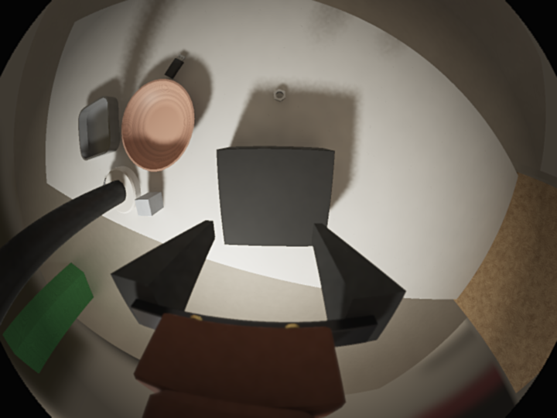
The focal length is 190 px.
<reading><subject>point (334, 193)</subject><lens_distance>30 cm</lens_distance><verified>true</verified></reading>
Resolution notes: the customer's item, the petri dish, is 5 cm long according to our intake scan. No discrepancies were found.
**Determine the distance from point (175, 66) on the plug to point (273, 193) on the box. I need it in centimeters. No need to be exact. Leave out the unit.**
26

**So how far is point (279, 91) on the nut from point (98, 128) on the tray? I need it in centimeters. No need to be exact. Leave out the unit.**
37

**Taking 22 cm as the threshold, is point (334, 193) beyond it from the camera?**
yes

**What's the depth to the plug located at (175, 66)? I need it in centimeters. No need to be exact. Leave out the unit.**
21

